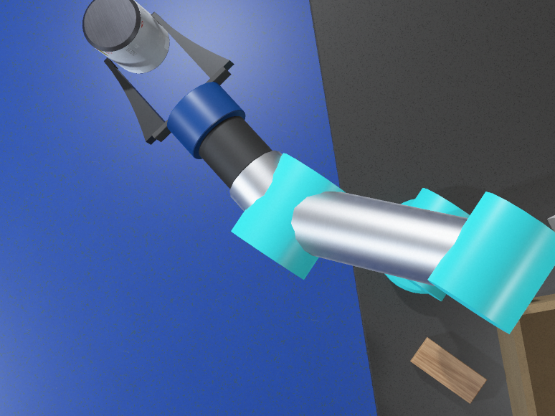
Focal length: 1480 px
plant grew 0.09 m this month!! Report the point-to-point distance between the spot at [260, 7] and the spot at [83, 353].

0.79 m

